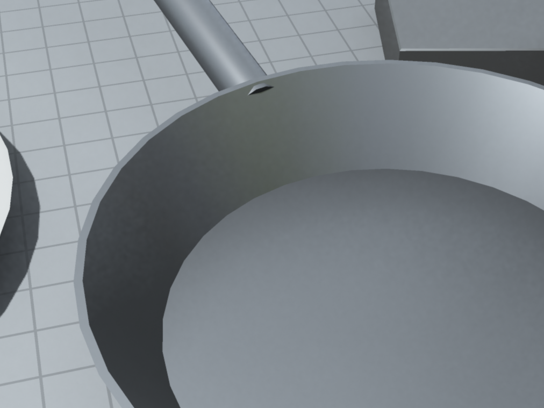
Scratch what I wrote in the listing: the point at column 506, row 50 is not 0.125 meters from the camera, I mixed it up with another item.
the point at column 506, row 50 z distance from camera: 0.451 meters
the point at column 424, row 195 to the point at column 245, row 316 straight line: 0.106 meters
